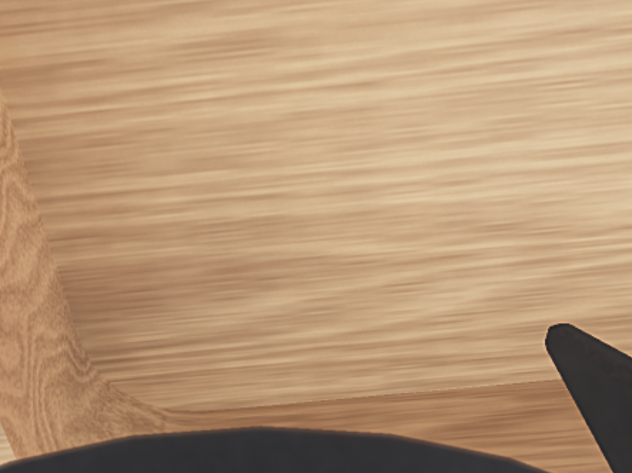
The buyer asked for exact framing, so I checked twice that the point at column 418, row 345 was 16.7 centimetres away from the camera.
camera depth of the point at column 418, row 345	16.7 centimetres.
